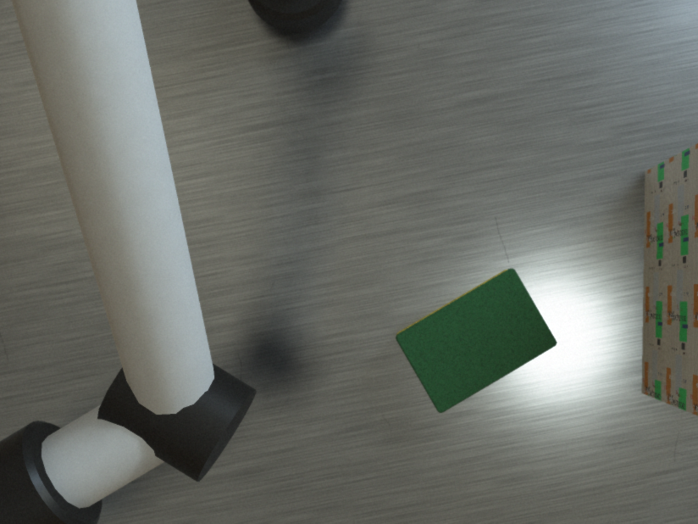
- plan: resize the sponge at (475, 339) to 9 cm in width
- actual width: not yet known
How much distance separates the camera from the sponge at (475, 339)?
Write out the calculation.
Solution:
Actual size ≈ 6.2 cm
Opposite edges: (452, 300), (498, 378)
Apparent size = √((498 − 452)² + (378 − 300)²) = 91 px
Focal length ≈ 890 px
Depth = focal length × actual size / apparent size = 890 × 6.2 / 91 = 60.6 cm
